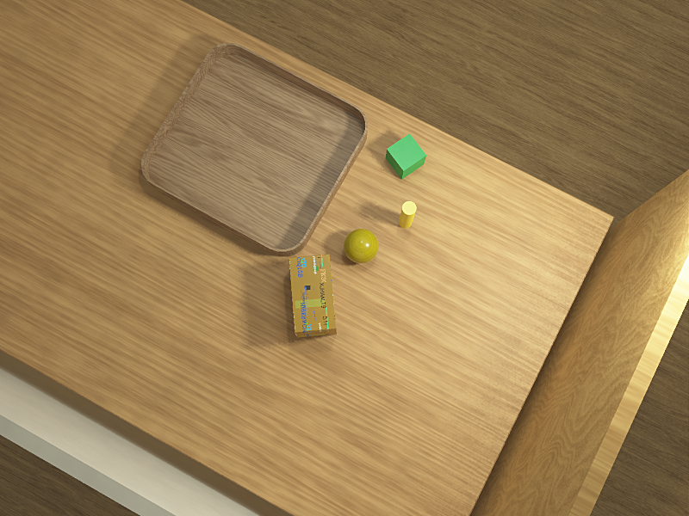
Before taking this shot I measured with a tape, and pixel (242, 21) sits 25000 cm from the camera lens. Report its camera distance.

Roughly 217 cm. The 25000 cm figure must have the wrong number or unit.

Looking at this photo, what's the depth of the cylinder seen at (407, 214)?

Roughly 125 cm

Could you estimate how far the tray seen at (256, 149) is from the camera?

Roughly 136 cm

